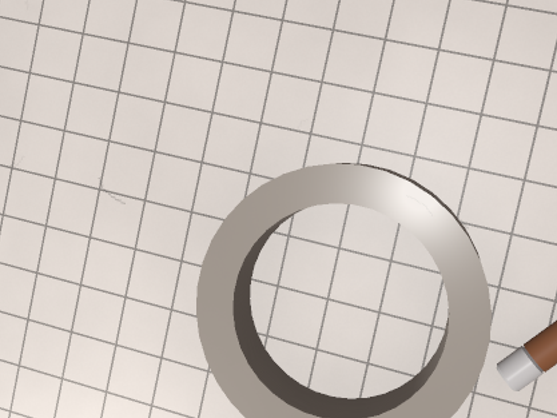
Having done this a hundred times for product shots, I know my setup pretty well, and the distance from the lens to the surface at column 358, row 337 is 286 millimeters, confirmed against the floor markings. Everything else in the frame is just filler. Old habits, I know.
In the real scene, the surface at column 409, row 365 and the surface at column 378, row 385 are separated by 14 millimeters, point to point.
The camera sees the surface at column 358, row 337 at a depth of 286 millimeters.
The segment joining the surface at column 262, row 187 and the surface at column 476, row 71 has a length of 89 millimeters.
